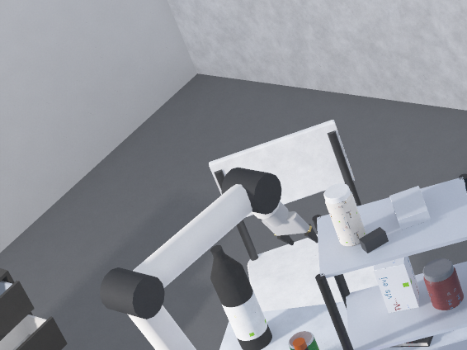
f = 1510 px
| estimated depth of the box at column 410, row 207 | 330 cm |
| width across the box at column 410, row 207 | 7 cm |
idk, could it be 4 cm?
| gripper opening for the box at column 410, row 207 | 7 cm |
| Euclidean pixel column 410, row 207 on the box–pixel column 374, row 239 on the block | 12 cm |
